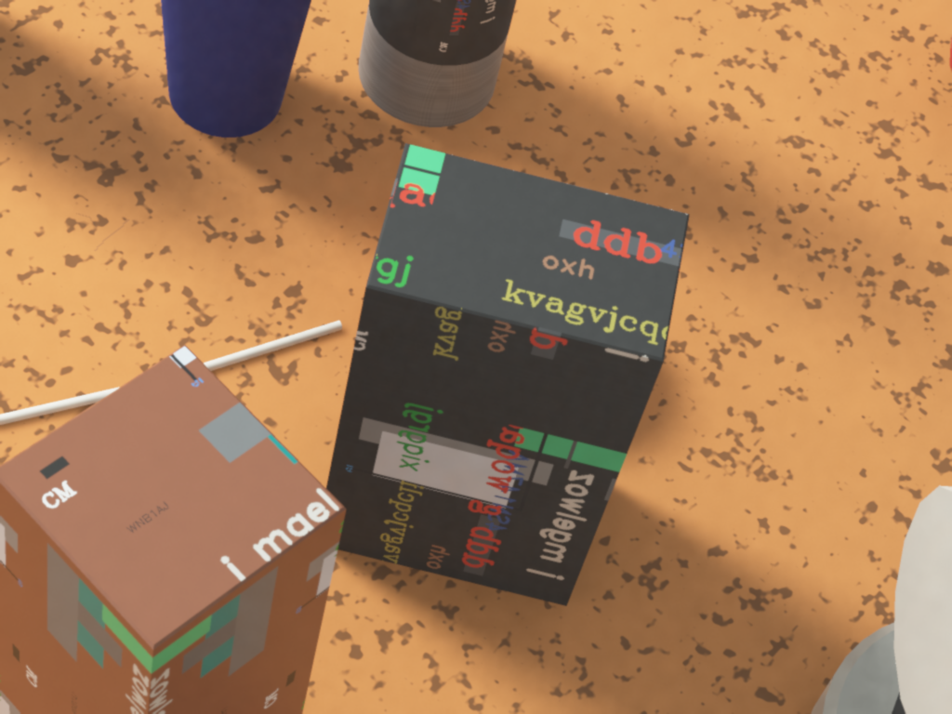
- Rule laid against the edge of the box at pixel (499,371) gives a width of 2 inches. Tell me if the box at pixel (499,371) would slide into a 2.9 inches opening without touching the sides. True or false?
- True.
